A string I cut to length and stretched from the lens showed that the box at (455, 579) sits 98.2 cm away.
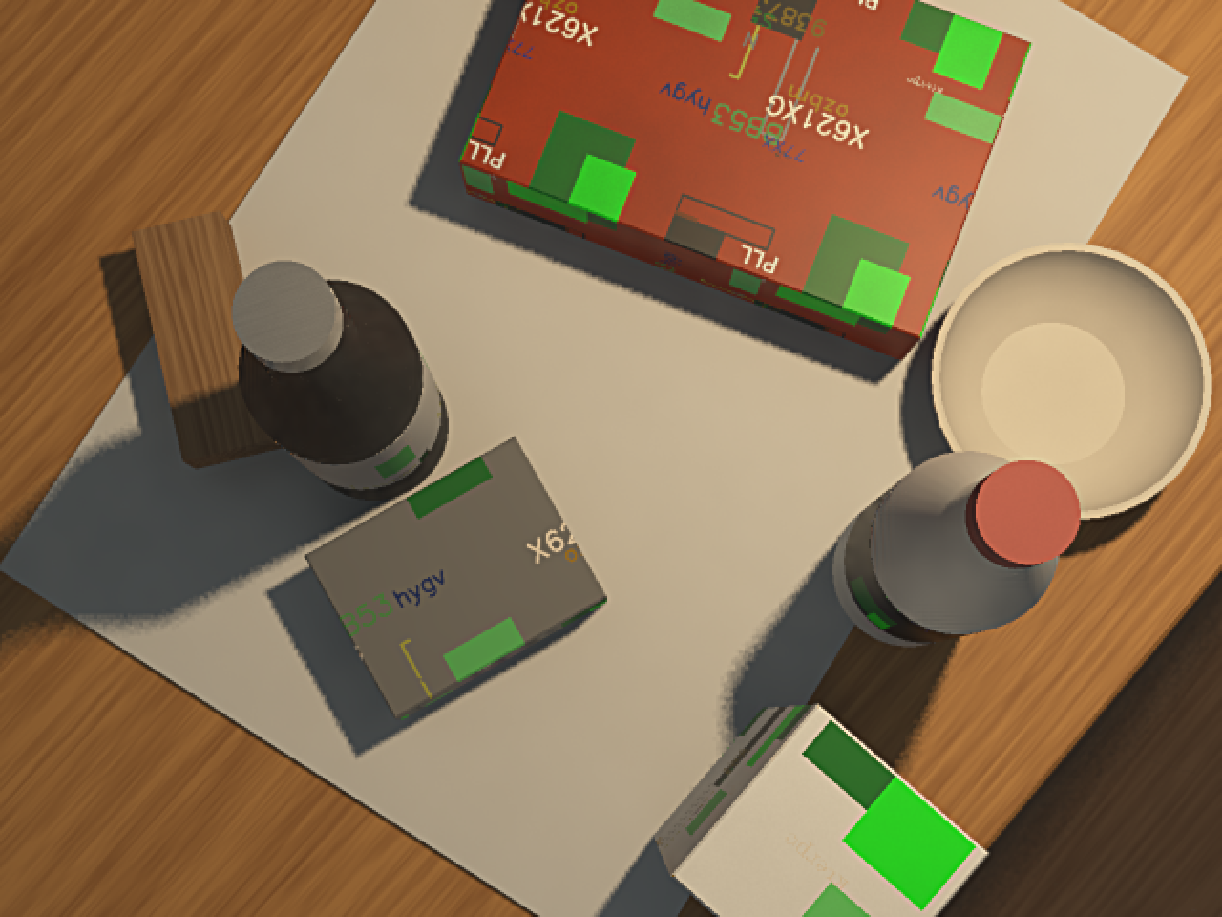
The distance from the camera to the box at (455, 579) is 98.2 cm.
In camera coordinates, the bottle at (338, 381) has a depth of 80.3 cm.
